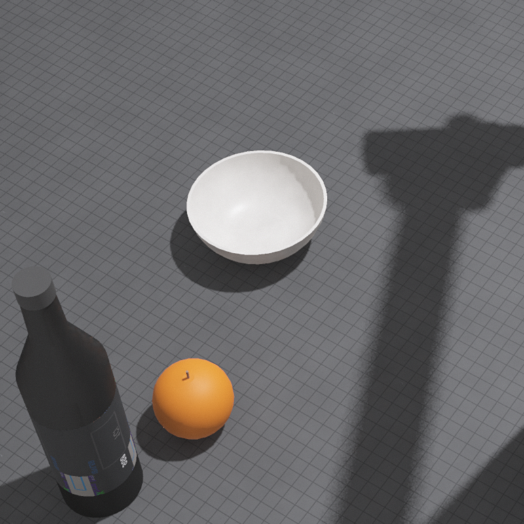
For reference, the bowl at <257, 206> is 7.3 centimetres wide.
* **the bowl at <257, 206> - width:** 7.3 centimetres
